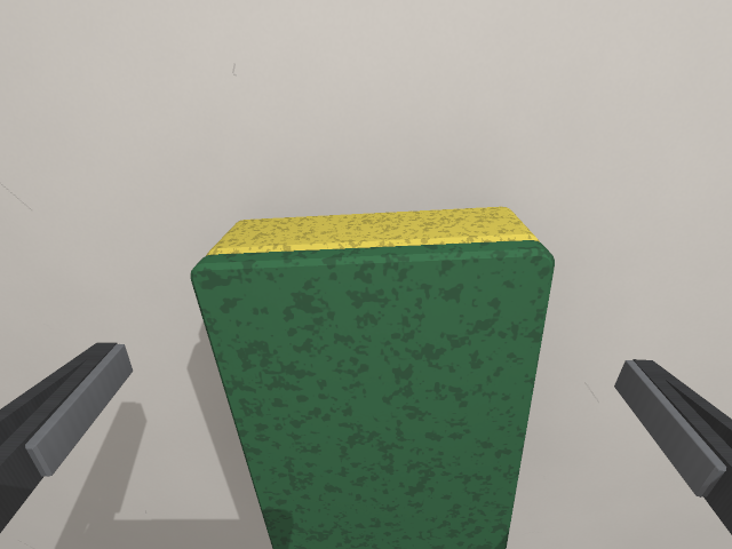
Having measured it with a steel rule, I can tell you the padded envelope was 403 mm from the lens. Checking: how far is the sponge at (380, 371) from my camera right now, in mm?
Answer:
83
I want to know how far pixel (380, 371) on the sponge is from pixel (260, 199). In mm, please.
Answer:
49
